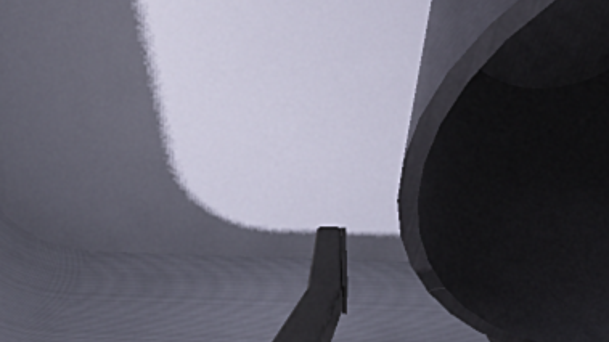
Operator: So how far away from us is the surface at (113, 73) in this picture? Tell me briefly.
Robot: Maybe 168 mm.
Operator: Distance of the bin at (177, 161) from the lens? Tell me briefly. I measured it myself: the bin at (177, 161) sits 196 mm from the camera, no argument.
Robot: Using the given value, 196 mm.
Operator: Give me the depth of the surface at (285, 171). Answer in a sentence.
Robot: That's 196 mm.
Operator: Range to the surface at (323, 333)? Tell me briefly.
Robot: Depth: 130 mm.
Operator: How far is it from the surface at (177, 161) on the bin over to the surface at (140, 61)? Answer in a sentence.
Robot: I get 37 mm.
